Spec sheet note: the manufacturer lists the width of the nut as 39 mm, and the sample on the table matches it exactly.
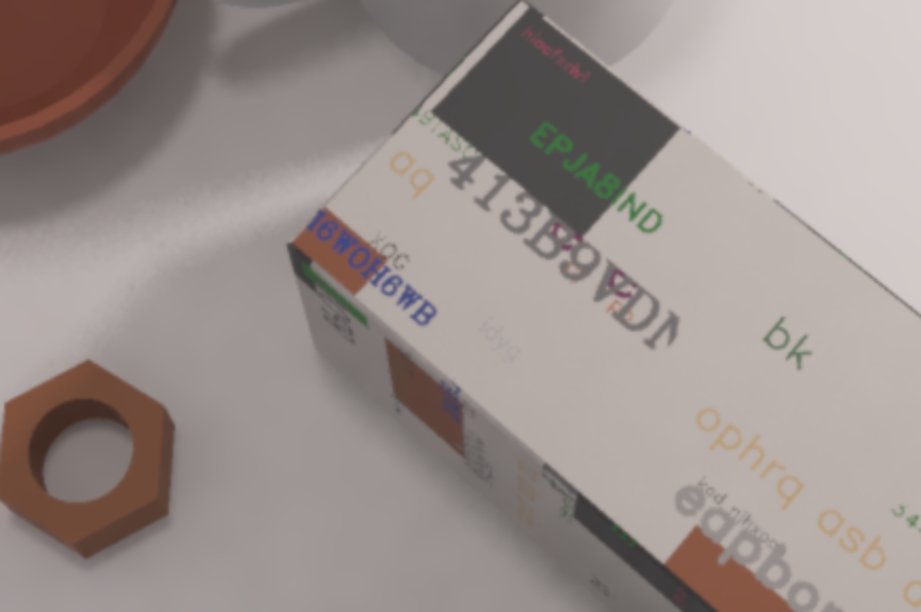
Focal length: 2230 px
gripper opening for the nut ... 39 mm
